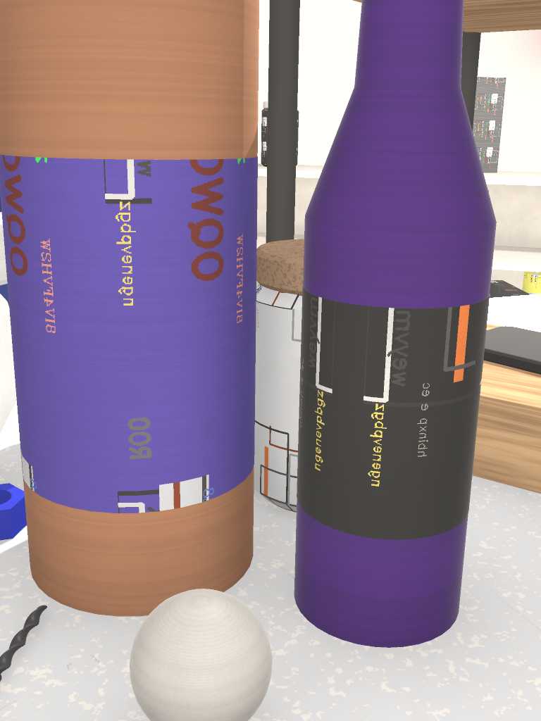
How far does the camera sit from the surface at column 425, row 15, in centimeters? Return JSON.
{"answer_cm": 22}
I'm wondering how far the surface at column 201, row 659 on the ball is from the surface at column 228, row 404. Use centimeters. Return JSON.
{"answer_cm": 9.2}
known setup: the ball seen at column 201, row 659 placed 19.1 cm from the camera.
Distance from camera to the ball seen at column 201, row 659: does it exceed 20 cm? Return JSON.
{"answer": false}
